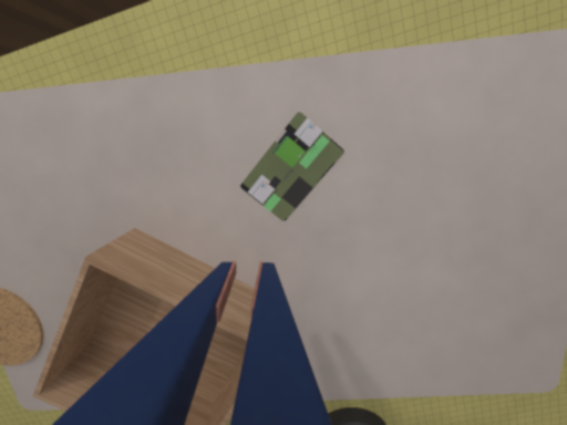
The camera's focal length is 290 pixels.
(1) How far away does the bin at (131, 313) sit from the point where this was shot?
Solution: 305 mm
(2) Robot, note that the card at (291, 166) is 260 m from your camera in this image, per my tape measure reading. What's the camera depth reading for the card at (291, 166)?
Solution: About 259 mm, going by the photo. Is 260 m a typo?
